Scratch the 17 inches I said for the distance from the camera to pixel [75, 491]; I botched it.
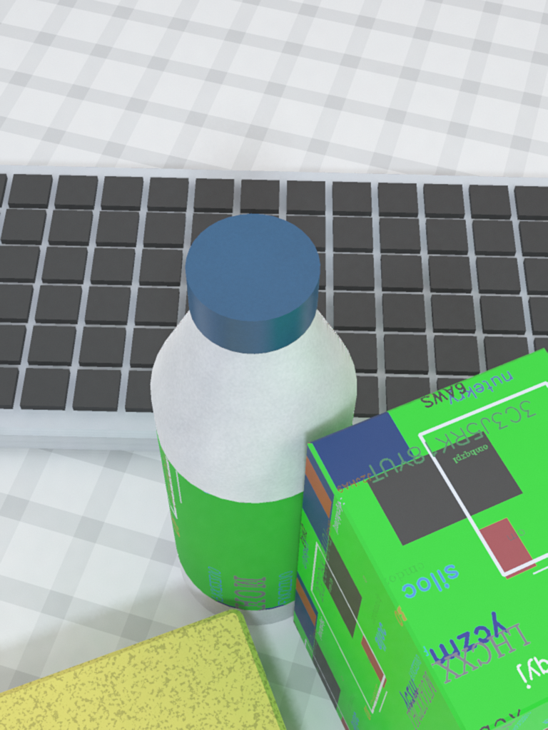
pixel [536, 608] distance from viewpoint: 9.1 inches.
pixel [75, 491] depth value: 15.3 inches.
